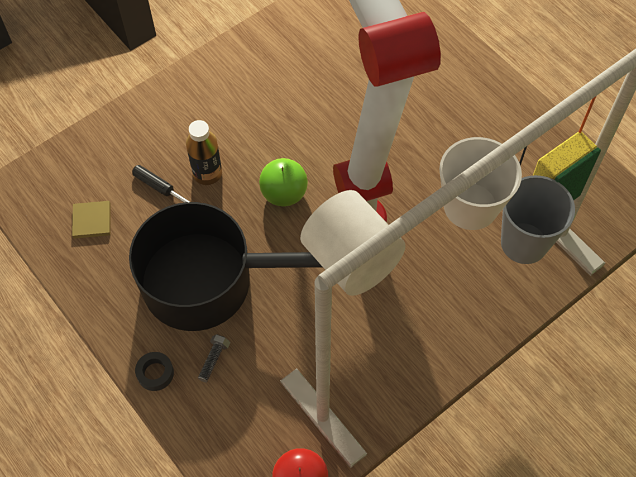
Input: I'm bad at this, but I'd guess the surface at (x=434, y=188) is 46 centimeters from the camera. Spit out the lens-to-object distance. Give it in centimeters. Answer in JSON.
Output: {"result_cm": 154.8}
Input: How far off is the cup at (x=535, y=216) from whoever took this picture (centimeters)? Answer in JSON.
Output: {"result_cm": 120.4}
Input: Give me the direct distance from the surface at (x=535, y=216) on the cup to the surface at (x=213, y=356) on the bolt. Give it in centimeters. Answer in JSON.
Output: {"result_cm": 50.6}
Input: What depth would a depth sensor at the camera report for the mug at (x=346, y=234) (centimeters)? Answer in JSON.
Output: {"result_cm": 101}
